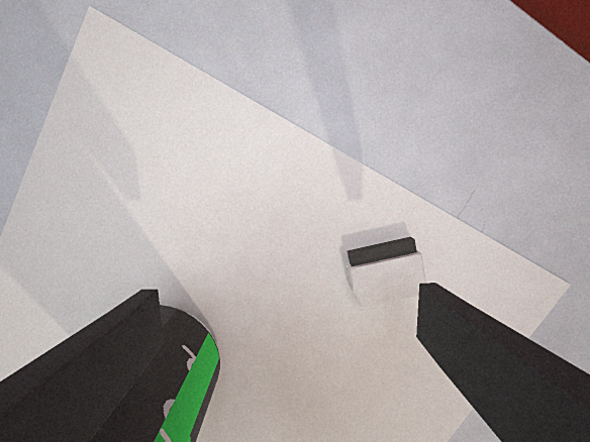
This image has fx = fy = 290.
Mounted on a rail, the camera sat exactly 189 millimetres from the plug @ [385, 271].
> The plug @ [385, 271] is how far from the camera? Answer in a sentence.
The depth is 189 millimetres.
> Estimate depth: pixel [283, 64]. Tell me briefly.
Depth: 178 millimetres.
